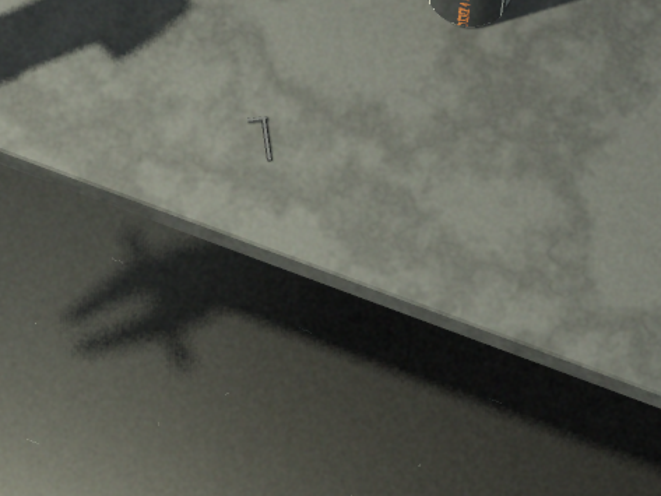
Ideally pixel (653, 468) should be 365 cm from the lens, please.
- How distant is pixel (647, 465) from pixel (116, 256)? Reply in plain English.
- Approximately 57 cm.
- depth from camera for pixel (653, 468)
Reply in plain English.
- The camera is 220 cm from pixel (653, 468).
